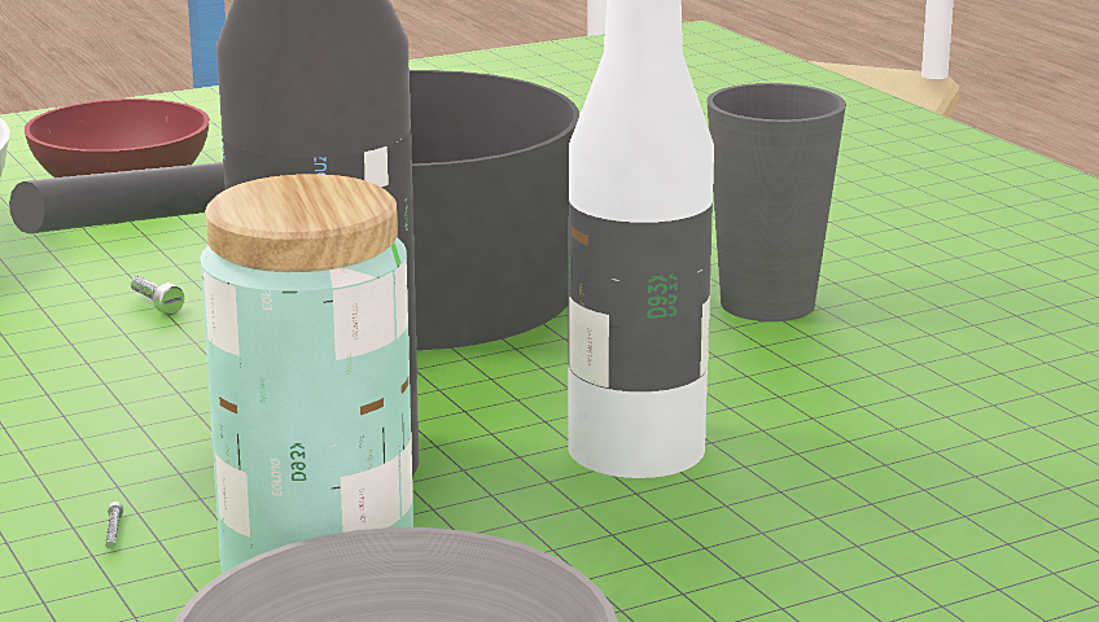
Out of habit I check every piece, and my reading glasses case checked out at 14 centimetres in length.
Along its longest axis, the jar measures 13 centimetres.
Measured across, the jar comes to 7 centimetres.
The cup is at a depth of 102 centimetres.
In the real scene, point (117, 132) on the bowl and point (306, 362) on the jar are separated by 59 centimetres, point to point.
